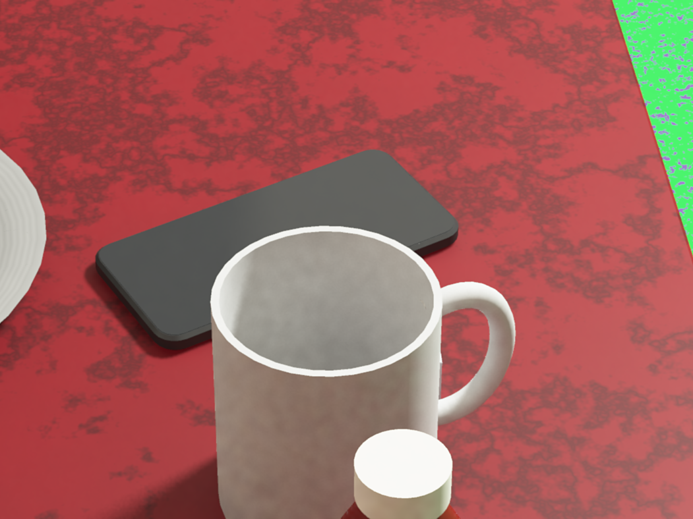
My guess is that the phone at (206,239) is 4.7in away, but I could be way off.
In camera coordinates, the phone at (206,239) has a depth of 42.7in.
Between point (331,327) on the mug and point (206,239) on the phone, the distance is 5in.
